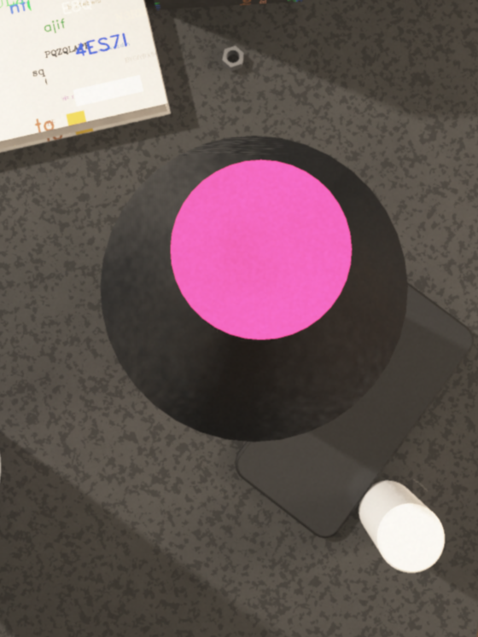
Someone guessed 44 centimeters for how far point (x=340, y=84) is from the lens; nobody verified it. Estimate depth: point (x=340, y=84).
42.2 centimeters

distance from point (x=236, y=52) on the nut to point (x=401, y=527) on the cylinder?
30.7 centimeters

